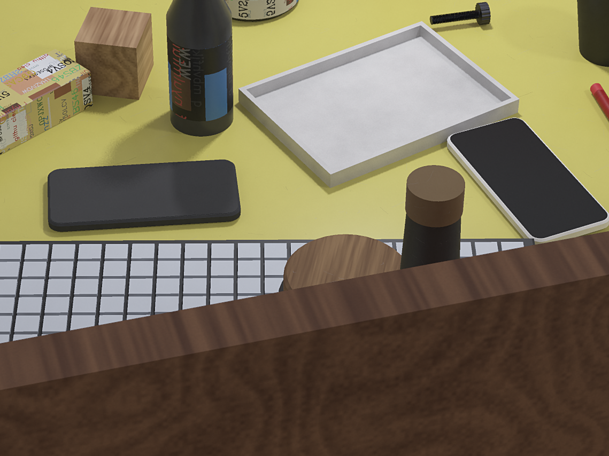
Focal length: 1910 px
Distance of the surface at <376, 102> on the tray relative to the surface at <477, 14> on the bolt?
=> 5.8 in
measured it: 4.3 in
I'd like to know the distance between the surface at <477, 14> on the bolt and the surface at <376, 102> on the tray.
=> 4.3 in
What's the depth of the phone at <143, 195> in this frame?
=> 41.9 in
